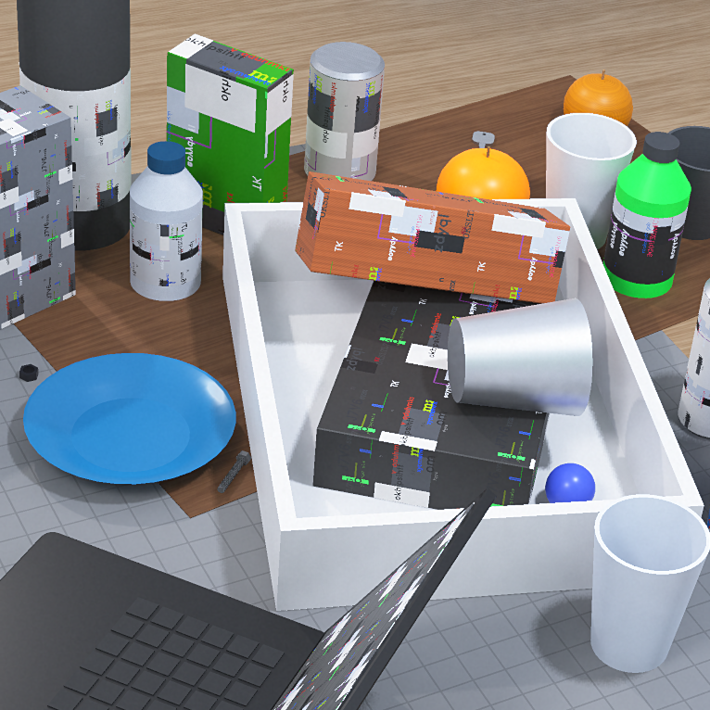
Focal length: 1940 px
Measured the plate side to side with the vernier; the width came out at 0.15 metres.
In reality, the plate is 0.15 metres wide.
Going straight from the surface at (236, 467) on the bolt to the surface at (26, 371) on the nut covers 0.19 metres.
